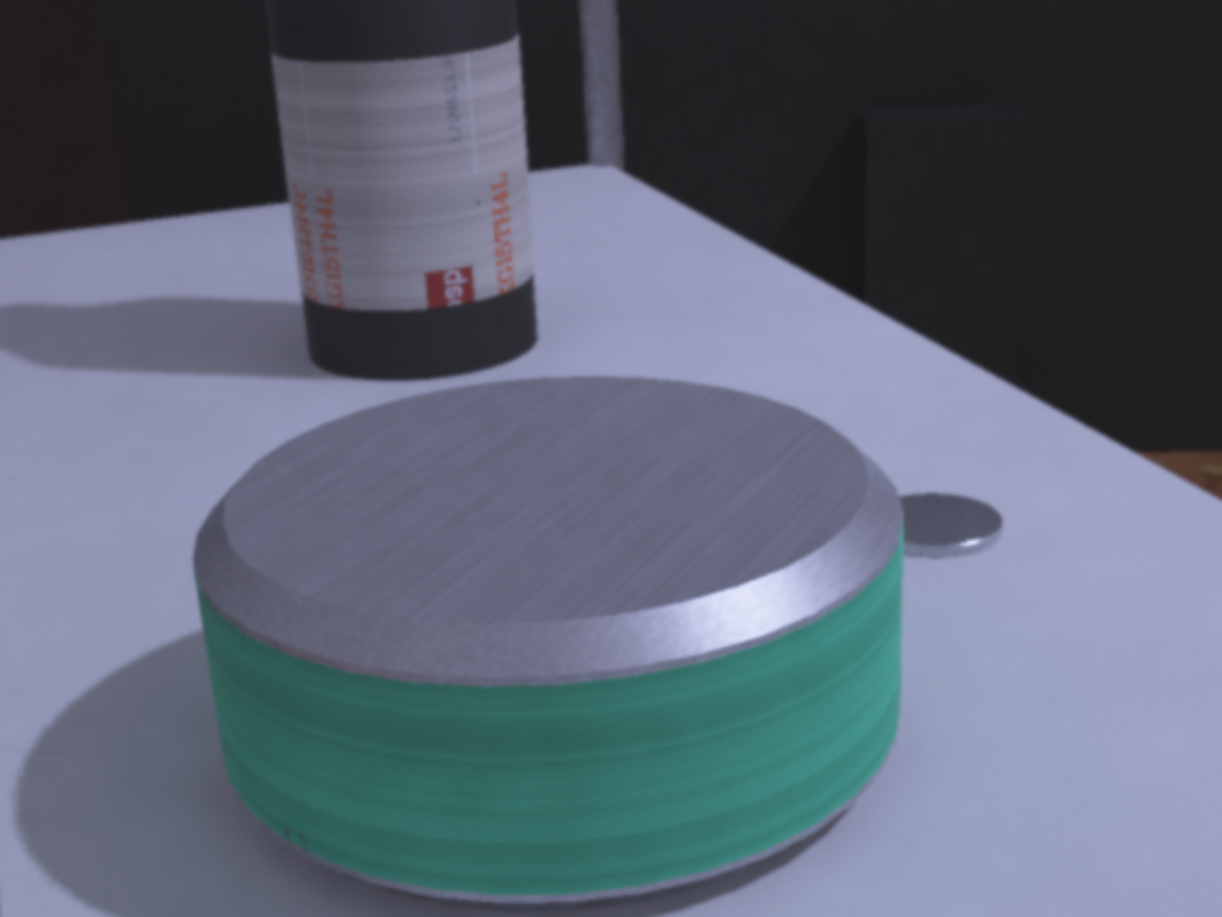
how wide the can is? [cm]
I'd say 7.9 cm.
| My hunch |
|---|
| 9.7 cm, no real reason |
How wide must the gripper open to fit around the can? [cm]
Around 7.9 cm, I'd say.
